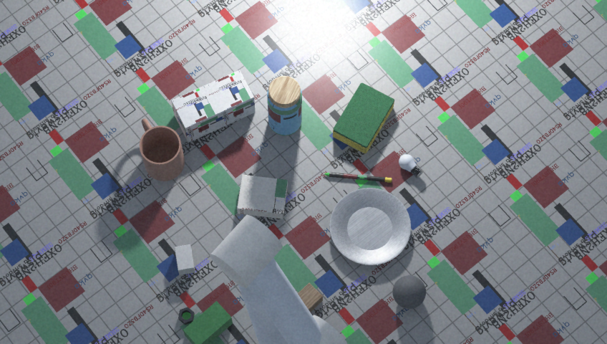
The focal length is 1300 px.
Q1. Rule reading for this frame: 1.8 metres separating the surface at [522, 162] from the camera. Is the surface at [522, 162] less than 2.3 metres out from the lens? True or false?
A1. True

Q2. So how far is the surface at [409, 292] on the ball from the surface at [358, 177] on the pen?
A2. 0.19 metres

